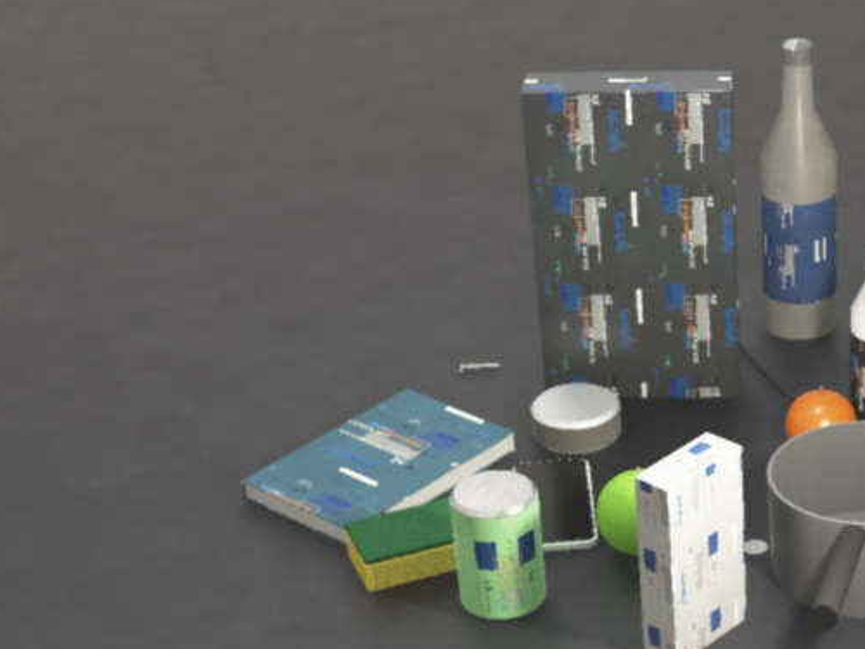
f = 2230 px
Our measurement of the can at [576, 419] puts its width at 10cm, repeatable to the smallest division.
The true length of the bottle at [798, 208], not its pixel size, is 37cm.
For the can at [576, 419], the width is 10cm.
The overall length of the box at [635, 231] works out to 40cm.
